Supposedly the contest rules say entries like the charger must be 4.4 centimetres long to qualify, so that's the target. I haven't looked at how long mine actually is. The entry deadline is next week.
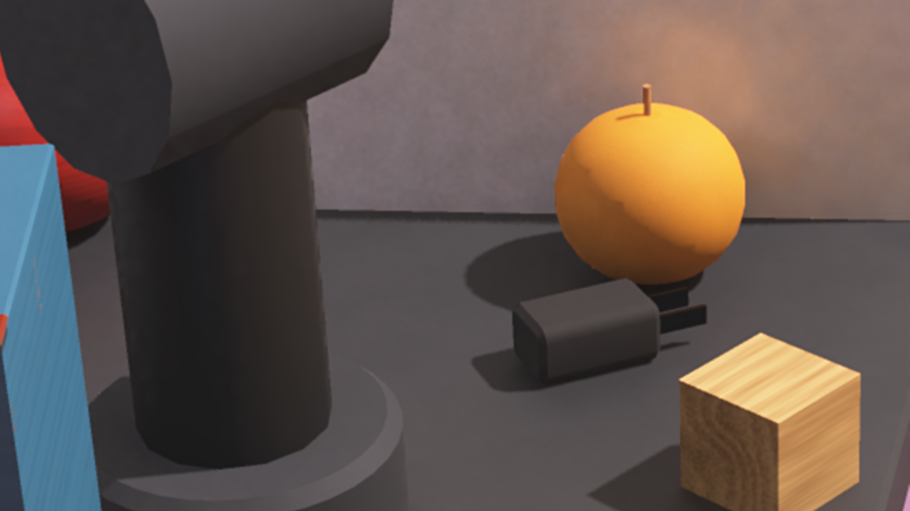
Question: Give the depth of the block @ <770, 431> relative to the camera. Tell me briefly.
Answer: I'd estimate 68.9 centimetres.

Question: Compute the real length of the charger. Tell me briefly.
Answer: Estimated 6 centimetres.

